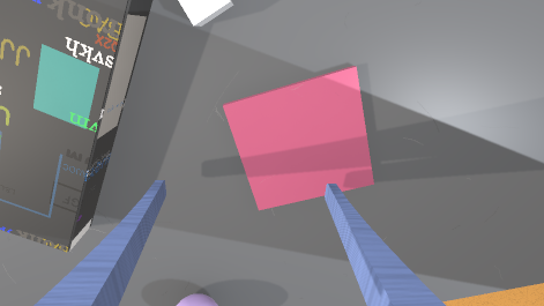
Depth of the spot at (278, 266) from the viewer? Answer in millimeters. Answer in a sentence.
The distance between the lens and the spot at (278, 266) is 210 mm.
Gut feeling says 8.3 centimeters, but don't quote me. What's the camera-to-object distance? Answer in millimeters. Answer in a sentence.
The spot at (278, 266) sits 210 mm from the camera.
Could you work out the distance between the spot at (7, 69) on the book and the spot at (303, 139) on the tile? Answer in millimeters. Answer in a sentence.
The Euclidean distance from the spot at (7, 69) on the book to the spot at (303, 139) on the tile measures 156 mm.
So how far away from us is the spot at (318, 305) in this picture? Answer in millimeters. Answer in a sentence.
The distance between the lens and the spot at (318, 305) is 230 mm.
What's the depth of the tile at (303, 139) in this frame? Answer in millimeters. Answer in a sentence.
Relative to the camera, the tile at (303, 139) sits at a depth of 162 mm.
